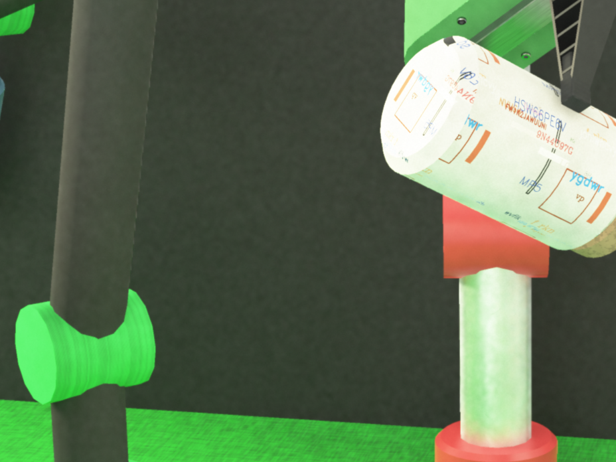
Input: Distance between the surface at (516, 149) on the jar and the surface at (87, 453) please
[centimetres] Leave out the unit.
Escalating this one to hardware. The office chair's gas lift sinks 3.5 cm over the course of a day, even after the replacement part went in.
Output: 54.2
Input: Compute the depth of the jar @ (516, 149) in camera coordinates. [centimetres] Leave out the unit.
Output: 89.7
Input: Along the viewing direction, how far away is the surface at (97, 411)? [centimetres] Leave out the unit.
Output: 133.7
